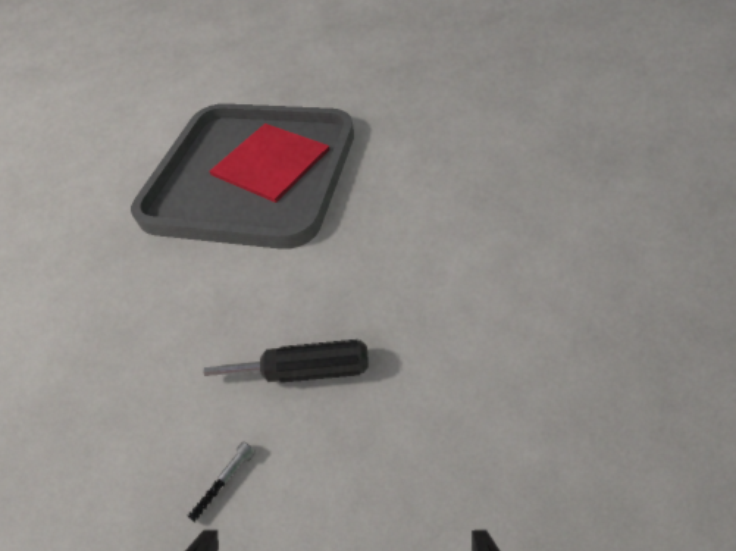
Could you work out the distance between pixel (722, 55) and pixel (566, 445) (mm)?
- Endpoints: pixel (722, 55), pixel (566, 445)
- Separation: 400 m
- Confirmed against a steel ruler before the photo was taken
That 400 m doesn't fit this picture. I'd estimate 399 millimeters.
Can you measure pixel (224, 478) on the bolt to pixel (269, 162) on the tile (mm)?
about 242 millimeters
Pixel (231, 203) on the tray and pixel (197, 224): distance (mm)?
about 35 millimeters
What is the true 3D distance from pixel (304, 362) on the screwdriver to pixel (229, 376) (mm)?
about 52 millimeters
